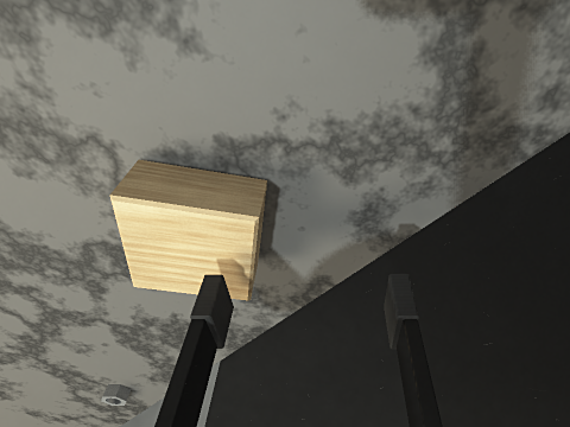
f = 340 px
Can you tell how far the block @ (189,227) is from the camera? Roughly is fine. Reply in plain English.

Measured from the camera, the block @ (189,227) is 5 in away.

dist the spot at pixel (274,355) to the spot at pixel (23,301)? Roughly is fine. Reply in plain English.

The distance from the spot at pixel (274,355) to the spot at pixel (23,301) is 15 in.

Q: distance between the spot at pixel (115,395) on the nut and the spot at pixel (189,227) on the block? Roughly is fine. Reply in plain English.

In the real scene, the spot at pixel (115,395) on the nut and the spot at pixel (189,227) on the block are separated by 10 in, point to point.

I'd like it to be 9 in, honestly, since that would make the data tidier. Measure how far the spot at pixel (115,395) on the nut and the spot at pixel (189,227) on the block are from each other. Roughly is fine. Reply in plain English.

The straight-line distance between the spot at pixel (115,395) on the nut and the spot at pixel (189,227) on the block is 10 in.

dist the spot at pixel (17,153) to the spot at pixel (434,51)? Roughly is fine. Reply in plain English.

A straight line from the spot at pixel (17,153) to the spot at pixel (434,51) would be 7 in long.

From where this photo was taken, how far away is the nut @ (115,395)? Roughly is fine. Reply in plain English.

The range from the camera to the nut @ (115,395) is 12 in.

